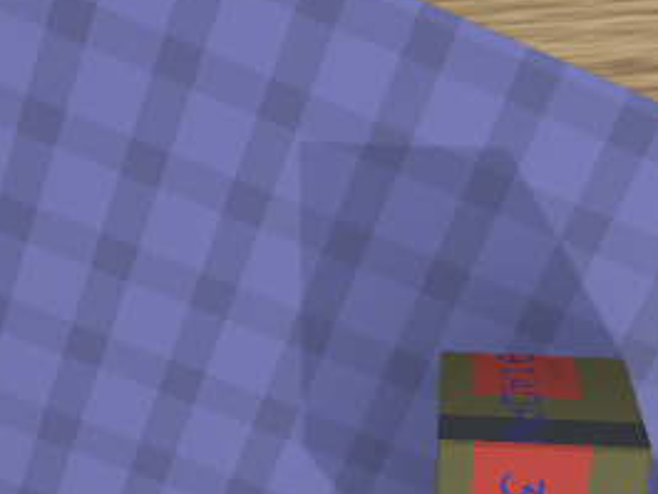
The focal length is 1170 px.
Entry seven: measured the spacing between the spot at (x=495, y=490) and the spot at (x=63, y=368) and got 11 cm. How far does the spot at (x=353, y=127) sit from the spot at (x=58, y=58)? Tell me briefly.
Straight line: 6.4 cm.
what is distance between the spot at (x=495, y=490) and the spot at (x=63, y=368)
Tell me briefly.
Straight line: 11 cm.
